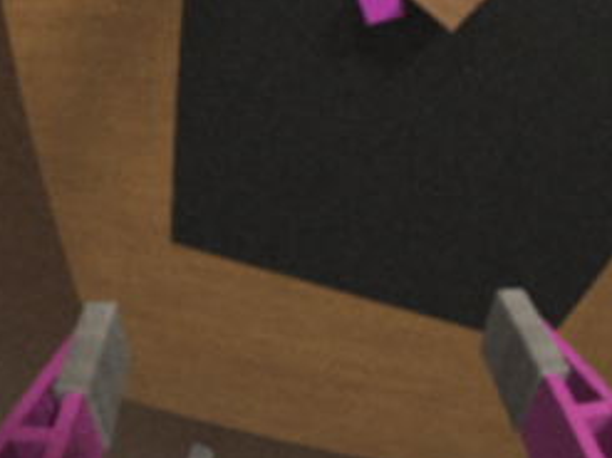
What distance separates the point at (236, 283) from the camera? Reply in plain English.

52.9 centimetres, roughly.

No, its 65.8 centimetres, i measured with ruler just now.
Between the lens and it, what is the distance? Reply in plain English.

It's 65.8 centimetres away.

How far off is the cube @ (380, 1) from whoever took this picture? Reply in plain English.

The depth is 38 centimetres.

